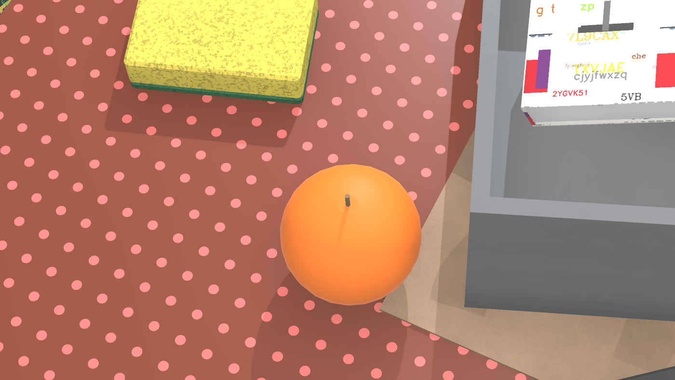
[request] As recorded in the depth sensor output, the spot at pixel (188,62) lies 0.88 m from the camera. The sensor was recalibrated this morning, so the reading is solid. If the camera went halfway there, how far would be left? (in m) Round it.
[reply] 0.44 m
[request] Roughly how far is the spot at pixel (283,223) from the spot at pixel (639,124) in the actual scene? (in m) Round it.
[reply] 0.22 m
